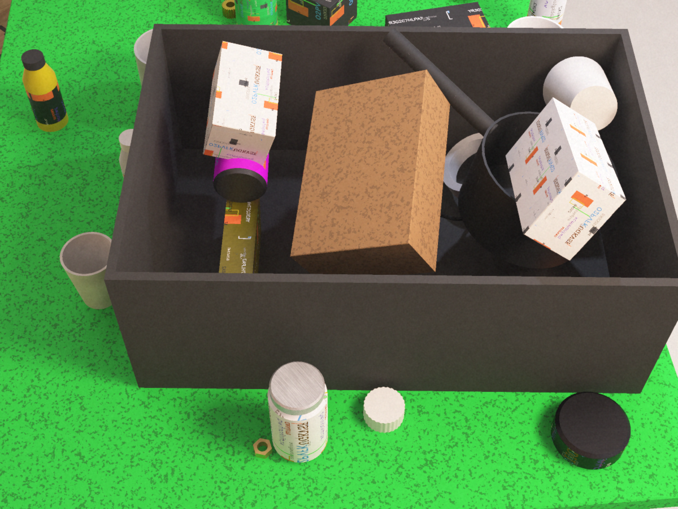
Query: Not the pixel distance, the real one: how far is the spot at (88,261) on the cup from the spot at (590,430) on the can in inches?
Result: 25.3
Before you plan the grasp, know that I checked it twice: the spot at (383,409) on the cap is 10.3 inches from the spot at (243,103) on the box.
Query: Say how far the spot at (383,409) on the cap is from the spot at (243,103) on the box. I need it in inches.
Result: 10.3
